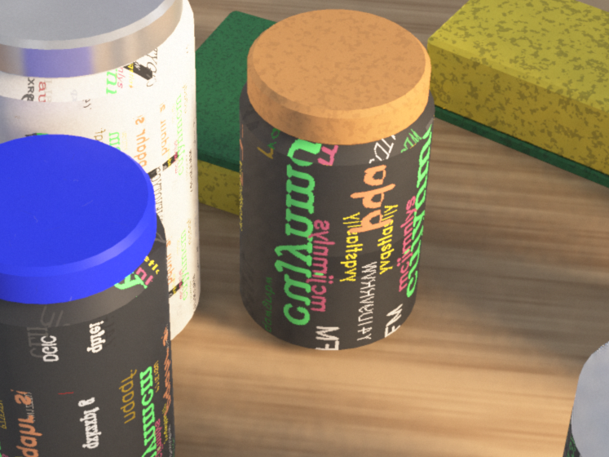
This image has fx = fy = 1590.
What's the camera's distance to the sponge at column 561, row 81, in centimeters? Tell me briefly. It's 67.7 centimeters away.
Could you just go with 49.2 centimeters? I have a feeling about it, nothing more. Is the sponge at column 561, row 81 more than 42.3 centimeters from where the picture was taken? yes
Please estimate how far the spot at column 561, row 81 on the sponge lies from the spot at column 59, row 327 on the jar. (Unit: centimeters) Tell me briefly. About 28.9 centimeters apart.
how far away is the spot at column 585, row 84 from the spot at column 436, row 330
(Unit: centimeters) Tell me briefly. Estimated: 13.3 centimeters.
